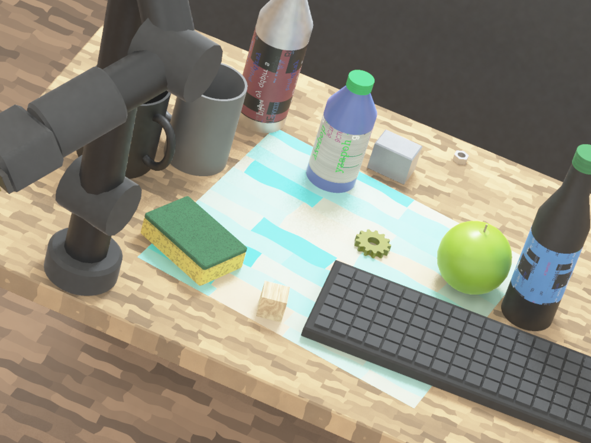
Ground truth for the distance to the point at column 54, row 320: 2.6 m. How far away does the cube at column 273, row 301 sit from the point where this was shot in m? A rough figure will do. 1.9
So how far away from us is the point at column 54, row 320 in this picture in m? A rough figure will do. 2.6
